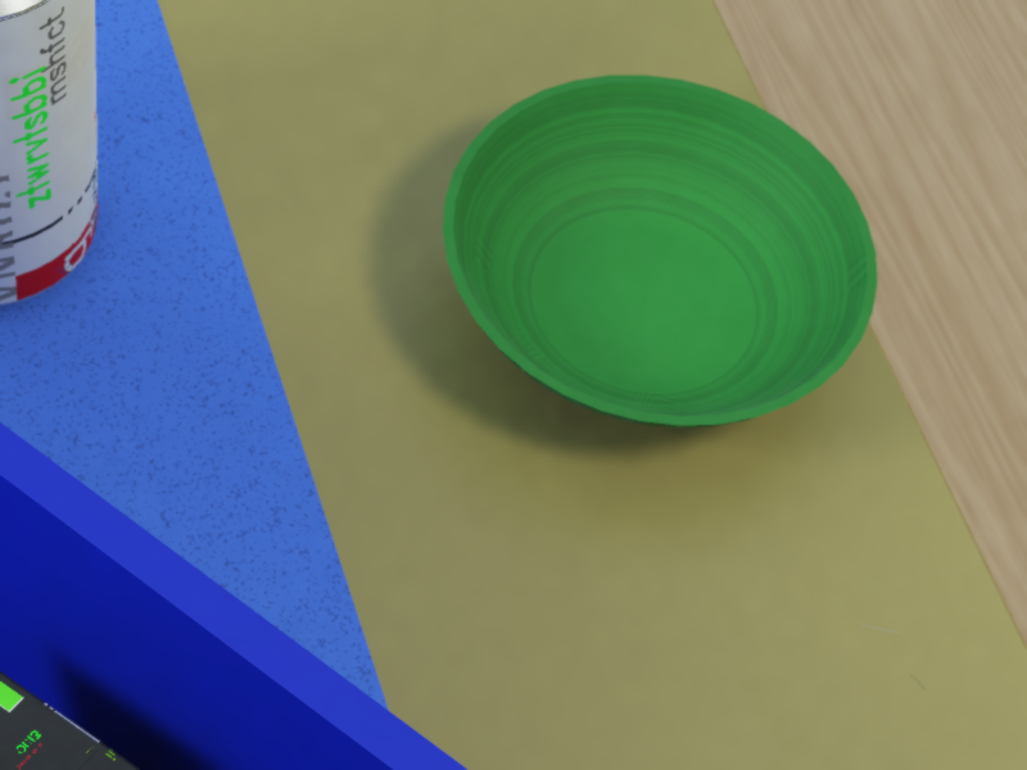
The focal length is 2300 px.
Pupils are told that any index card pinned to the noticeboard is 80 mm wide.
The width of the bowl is 123 mm.
